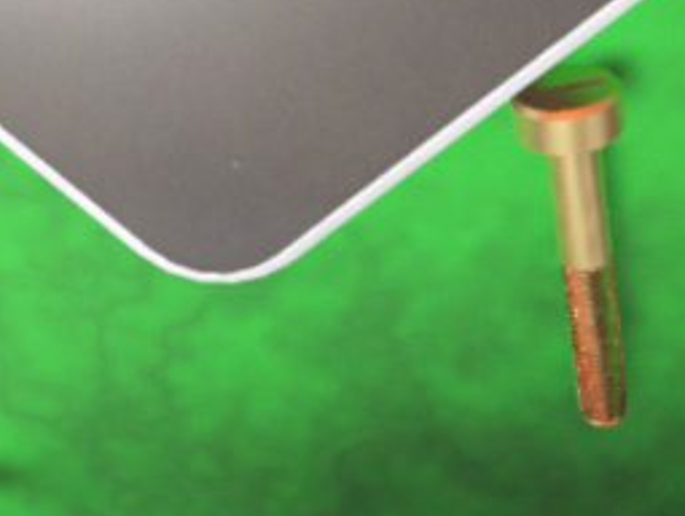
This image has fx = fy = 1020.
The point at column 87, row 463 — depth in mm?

121 mm.

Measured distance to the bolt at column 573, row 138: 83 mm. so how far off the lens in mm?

83 mm.

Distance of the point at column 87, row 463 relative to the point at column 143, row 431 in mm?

9 mm.

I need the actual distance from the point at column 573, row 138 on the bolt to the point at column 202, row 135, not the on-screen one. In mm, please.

31 mm.

